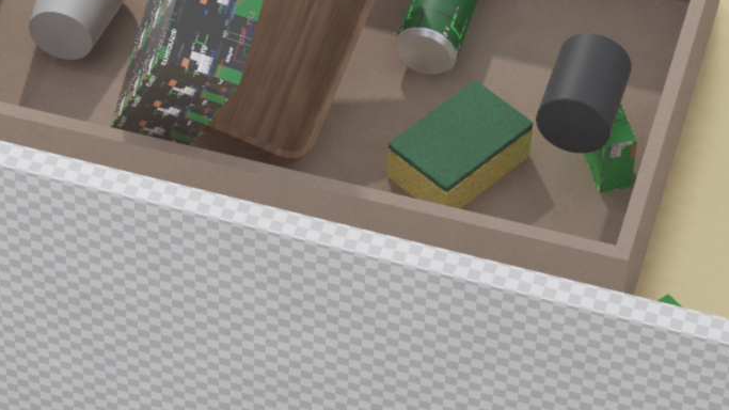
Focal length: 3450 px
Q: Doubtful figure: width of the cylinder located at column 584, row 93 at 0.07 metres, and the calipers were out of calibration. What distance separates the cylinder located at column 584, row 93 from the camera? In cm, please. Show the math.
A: Actual size ≈ 5.8 cm
Edges: (548, 81), (619, 105)
Apparent size = √((619 − 548)² + (105 − 81)²) = 75 px
Distance = focal length × actual size / apparent size = 3450 × 5.8 / 75 = 266.8 cm
